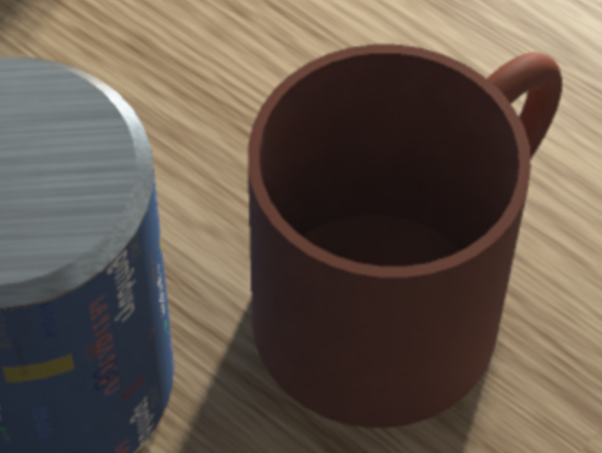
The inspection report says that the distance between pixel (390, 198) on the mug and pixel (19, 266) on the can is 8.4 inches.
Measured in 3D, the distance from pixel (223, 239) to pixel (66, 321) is 6.8 inches.
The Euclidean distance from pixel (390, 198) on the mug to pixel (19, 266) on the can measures 8.4 inches.
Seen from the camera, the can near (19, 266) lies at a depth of 22.4 inches.
